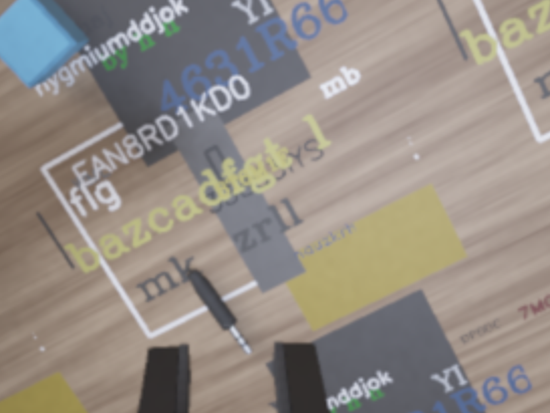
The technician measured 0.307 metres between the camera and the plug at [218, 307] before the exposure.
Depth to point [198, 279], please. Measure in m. 0.304
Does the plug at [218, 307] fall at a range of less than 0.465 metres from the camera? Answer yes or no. Yes.
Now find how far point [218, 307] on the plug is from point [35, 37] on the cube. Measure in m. 0.133
